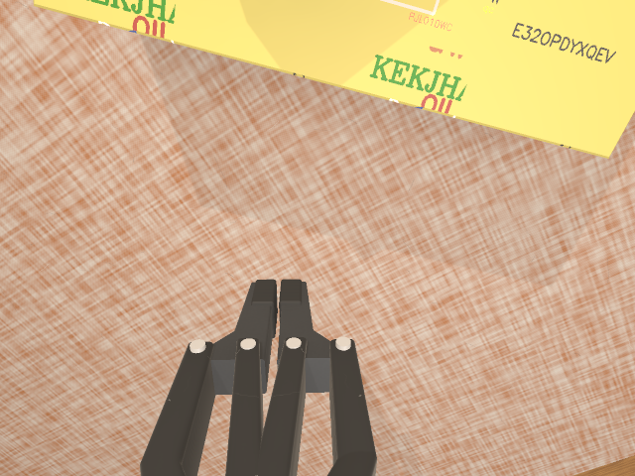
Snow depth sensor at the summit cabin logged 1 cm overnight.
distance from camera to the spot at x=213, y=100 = 22.9 cm.
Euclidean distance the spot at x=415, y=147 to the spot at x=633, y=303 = 20.1 cm.
